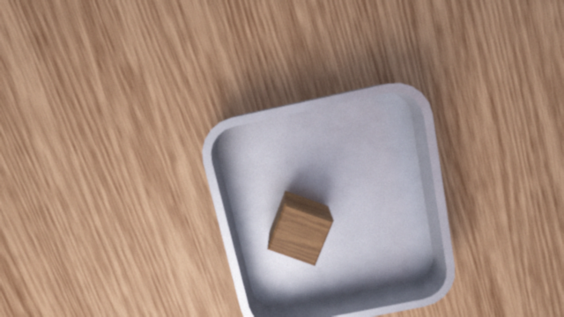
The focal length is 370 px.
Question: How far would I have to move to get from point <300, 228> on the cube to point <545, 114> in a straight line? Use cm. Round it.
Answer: about 18 cm

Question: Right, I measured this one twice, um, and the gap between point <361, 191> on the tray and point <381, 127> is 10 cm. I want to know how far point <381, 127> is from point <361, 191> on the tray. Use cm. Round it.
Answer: 10 cm

